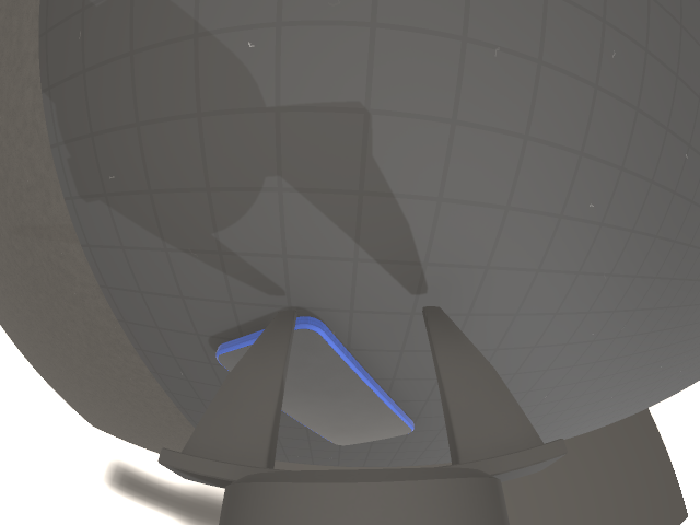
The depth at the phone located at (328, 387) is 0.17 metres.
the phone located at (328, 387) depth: 0.17 metres
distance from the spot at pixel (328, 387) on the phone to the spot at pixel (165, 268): 0.116 metres
